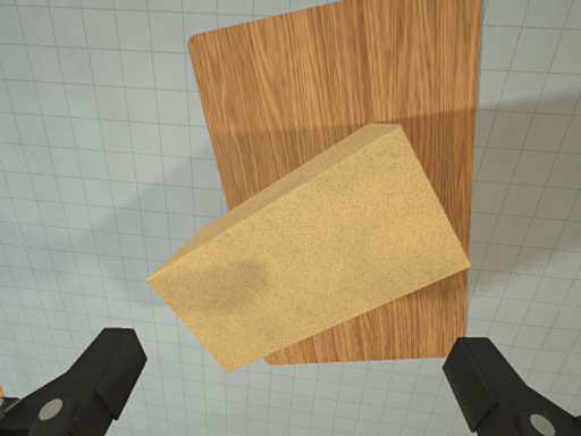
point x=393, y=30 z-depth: 18.6 cm
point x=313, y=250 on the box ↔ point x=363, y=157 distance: 5.6 cm
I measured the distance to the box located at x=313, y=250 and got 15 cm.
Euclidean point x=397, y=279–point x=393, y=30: 16.5 cm
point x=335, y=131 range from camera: 21 cm
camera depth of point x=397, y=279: 15.1 cm
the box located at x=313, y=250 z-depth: 15 cm
